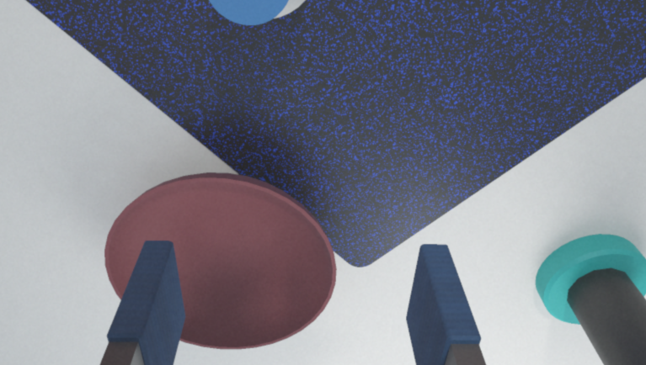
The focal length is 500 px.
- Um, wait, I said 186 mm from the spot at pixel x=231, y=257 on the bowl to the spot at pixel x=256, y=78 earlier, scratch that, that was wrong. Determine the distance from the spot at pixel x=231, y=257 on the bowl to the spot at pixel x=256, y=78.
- 161 mm.
